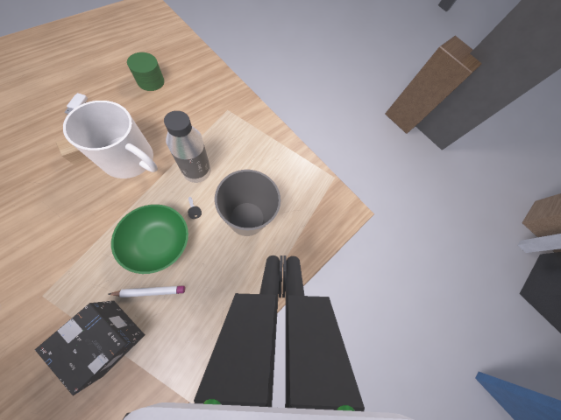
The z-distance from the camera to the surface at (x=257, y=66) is 1603 millimeters.
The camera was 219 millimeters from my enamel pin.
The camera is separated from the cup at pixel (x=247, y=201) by 378 millimeters.
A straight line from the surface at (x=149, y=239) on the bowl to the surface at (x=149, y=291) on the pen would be 77 millimeters long.
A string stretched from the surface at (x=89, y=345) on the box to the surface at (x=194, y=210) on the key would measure 202 millimeters.
